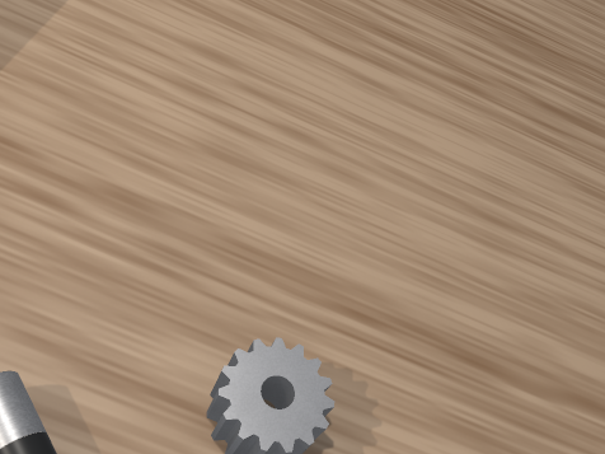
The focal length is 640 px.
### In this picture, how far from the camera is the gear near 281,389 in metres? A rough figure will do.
about 0.22 meters

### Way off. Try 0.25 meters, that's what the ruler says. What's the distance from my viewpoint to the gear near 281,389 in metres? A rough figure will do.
0.25 meters

